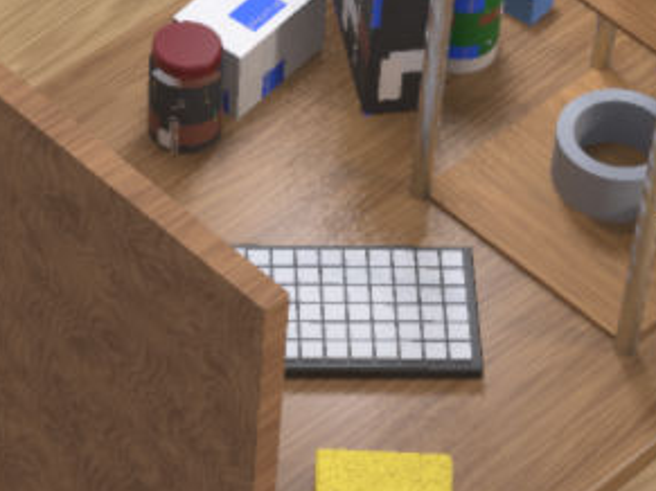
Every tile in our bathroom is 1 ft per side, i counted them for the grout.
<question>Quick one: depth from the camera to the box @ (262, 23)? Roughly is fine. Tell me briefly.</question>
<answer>Around 9 ft.</answer>
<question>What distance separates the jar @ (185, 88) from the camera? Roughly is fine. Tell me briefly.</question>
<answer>Looks like 9 ft.</answer>
